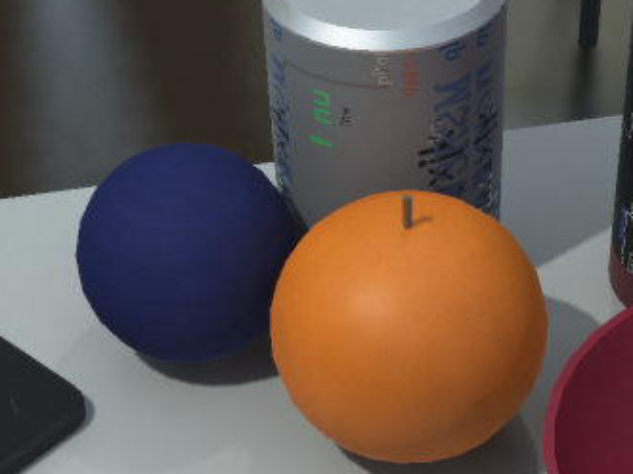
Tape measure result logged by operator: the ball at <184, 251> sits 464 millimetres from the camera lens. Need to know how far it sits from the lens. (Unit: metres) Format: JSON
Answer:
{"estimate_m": 0.464}
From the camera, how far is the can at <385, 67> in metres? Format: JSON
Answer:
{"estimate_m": 0.455}
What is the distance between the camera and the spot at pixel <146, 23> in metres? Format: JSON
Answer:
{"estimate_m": 2.301}
